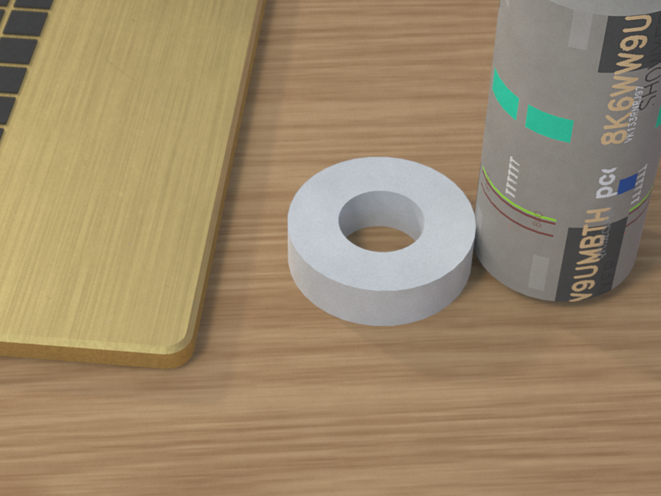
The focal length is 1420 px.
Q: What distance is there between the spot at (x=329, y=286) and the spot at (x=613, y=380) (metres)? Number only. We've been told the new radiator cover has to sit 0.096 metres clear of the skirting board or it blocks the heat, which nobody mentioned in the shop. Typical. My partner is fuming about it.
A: 0.105
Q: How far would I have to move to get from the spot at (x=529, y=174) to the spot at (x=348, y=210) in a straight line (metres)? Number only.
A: 0.084
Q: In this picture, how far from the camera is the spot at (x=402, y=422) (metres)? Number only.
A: 0.482
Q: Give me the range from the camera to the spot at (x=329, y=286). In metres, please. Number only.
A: 0.505
